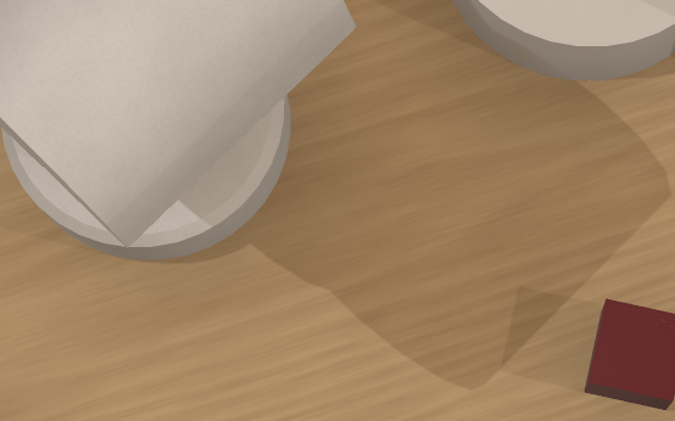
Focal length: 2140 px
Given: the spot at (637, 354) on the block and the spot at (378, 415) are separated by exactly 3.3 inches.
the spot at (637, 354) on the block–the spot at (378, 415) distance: 3.3 inches
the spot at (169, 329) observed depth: 26.3 inches
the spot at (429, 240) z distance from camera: 26.3 inches
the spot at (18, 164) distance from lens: 25.7 inches
